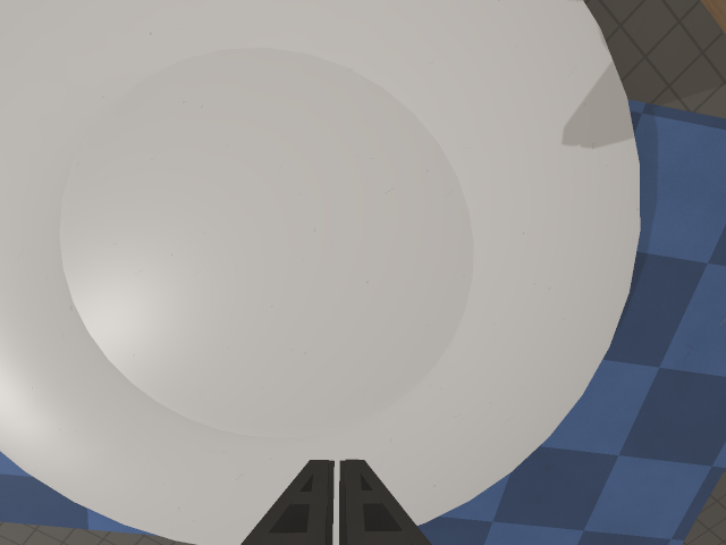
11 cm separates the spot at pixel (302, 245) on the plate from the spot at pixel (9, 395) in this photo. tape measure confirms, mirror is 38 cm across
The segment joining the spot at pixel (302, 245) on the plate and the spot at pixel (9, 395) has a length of 11 cm.
